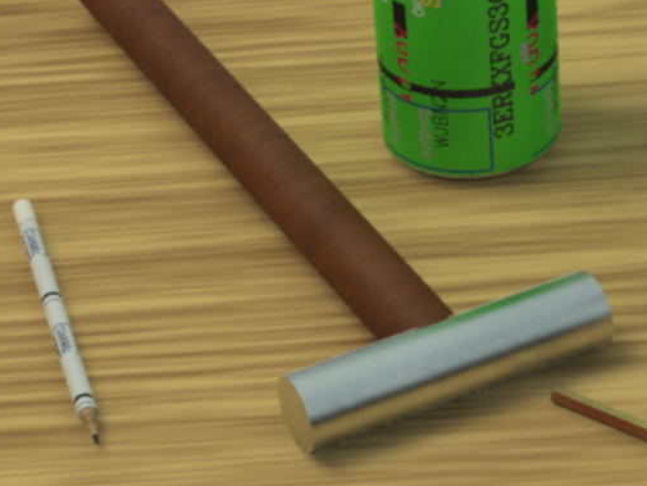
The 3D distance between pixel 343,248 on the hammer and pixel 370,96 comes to 13.7 centimeters.
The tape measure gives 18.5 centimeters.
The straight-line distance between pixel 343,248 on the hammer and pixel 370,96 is 18.5 centimeters.
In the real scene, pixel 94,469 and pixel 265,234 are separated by 18.9 centimeters, point to point.
